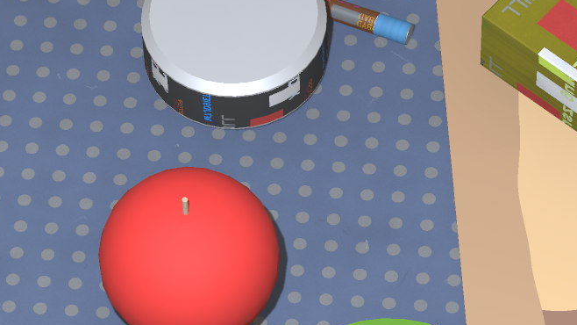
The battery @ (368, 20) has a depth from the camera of 1.84 metres.
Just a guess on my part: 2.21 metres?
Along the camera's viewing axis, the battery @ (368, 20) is 1.84 metres out.
